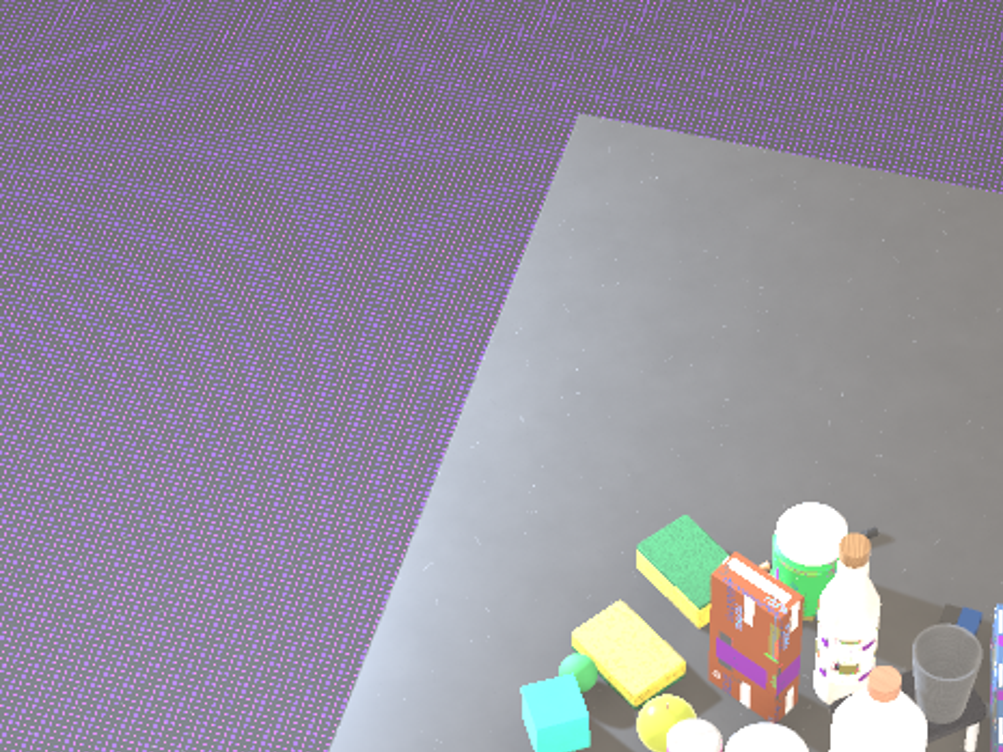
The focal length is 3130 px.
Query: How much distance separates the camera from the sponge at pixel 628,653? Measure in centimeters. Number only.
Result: 318
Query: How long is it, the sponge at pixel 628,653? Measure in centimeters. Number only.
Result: 11
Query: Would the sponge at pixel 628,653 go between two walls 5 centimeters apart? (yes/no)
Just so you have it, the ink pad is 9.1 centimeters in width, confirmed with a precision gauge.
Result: no
